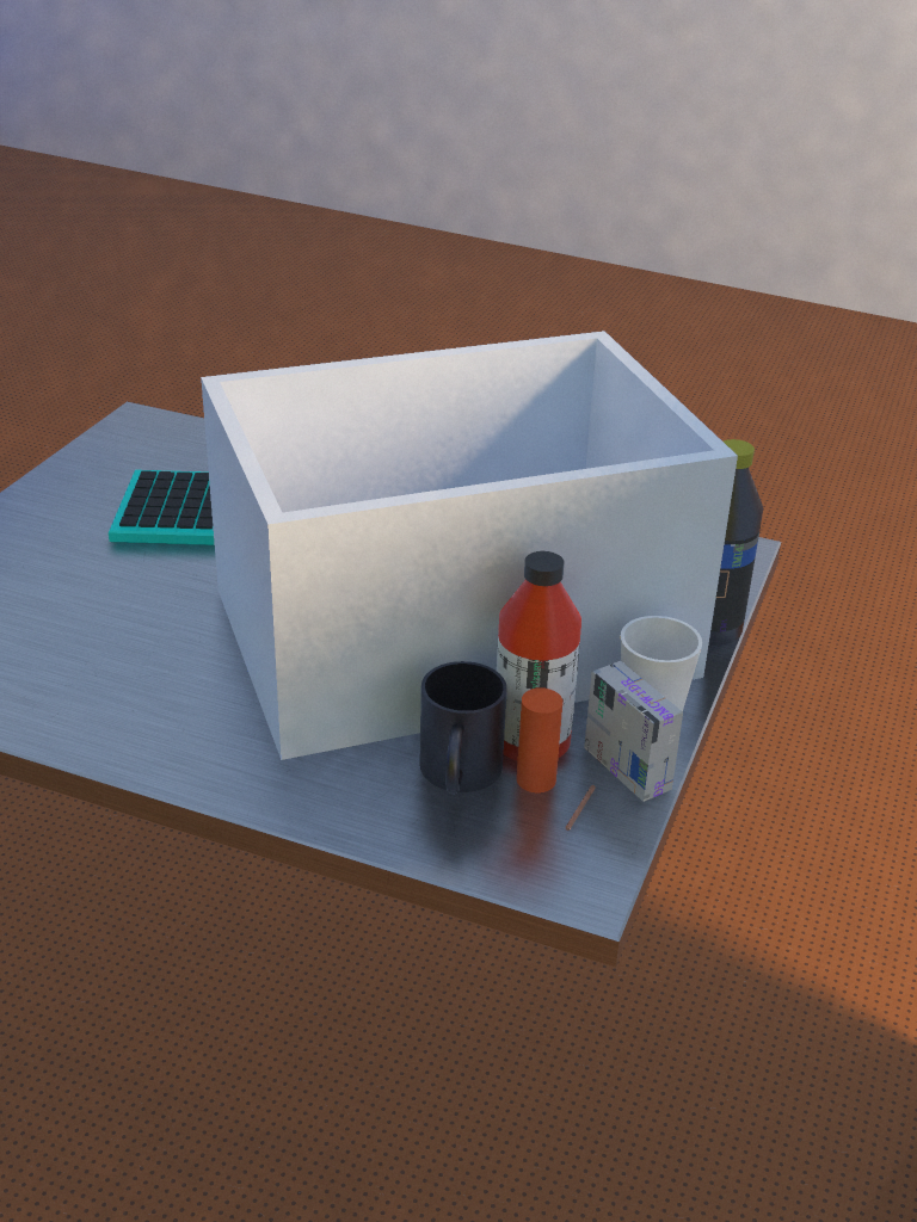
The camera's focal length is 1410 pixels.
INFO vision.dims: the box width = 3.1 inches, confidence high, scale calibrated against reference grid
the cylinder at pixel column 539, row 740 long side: 3 inches
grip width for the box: 3.1 inches
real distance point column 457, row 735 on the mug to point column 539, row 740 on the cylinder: 2.4 inches
